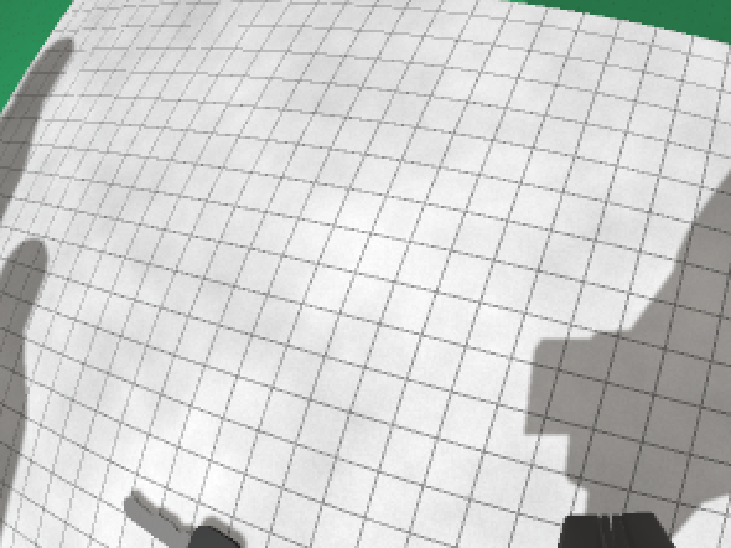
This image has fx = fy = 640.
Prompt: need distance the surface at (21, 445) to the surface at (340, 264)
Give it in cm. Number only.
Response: 14.6

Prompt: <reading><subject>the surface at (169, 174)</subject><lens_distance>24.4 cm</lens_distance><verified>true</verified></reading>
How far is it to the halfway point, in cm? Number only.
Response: 12.2

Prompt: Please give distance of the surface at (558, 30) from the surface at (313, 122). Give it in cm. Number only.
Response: 9.3

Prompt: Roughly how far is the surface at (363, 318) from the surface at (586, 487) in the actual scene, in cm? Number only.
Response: 8.2

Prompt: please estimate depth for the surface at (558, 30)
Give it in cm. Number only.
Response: 21.5

